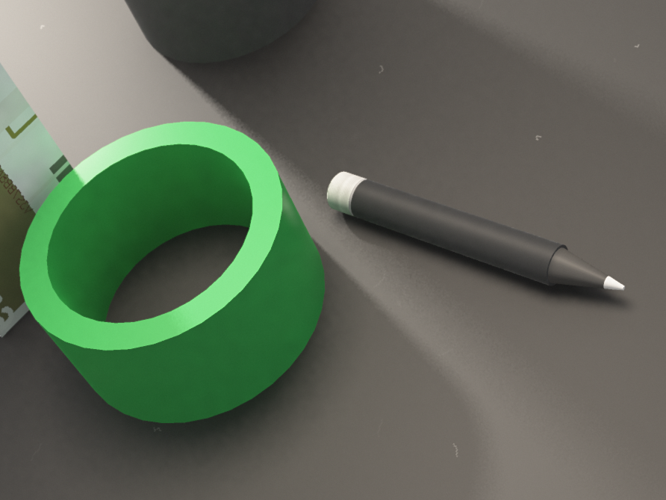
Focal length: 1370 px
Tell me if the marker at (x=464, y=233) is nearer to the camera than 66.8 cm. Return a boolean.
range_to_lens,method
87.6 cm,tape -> False
